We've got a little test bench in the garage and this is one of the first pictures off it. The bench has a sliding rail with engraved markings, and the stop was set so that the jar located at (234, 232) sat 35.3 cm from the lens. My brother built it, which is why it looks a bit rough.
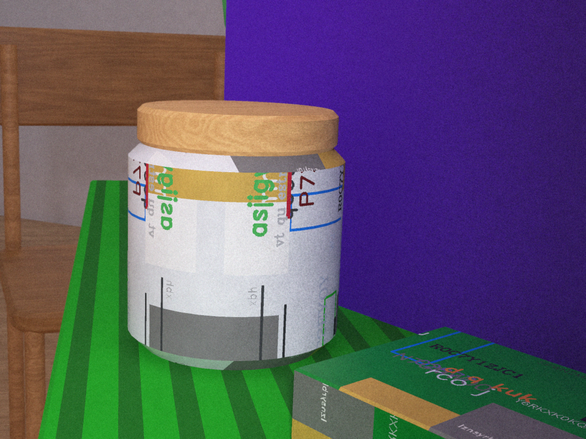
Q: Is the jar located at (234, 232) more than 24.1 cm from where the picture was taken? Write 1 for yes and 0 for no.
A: 1
